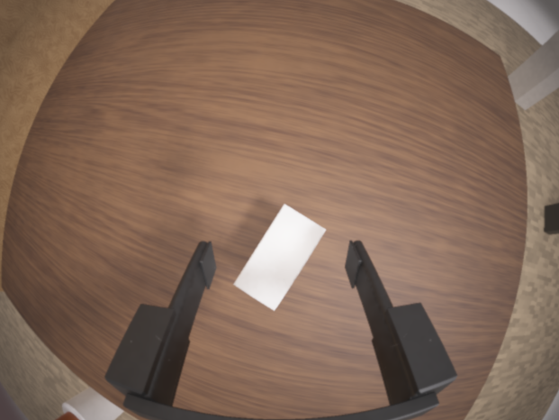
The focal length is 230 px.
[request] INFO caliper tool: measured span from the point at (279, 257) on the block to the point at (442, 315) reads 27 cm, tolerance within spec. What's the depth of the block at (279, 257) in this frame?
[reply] 21.2 cm
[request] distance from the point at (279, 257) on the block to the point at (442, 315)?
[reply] 27 cm
